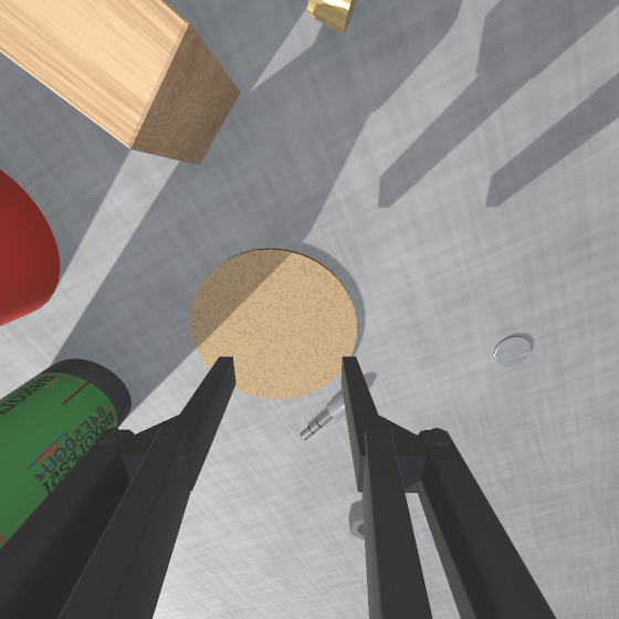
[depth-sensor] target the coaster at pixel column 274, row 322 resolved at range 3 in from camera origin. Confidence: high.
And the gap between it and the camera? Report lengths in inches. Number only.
3
